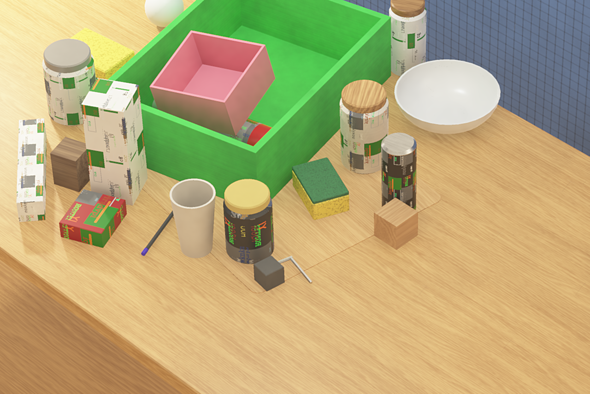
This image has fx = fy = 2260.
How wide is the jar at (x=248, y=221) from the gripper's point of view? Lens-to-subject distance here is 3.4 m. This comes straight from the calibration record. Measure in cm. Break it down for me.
Depth = 340.0 cm (as stated)
Edges: (224, 222), (273, 220)
Size in the image = sqrt((273 - 224)**2 + (222 - 220)**2) = 49 px
Real size = depth * size in the image / focal length = 340.0 * 49 / 2260 = 7.4 cm
